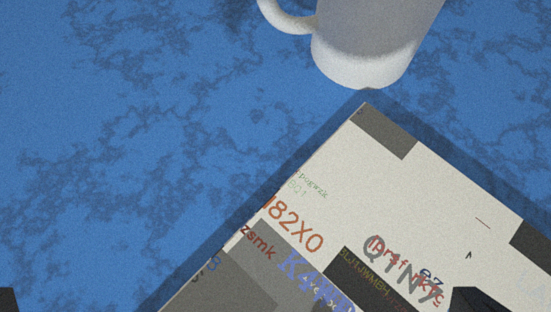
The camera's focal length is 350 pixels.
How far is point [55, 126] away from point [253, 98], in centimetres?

roughly 12 cm

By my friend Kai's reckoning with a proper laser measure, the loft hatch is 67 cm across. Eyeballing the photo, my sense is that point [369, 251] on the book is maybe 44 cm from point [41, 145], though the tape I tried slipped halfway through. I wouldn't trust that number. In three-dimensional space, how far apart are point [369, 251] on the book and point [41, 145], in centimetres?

roughly 19 cm

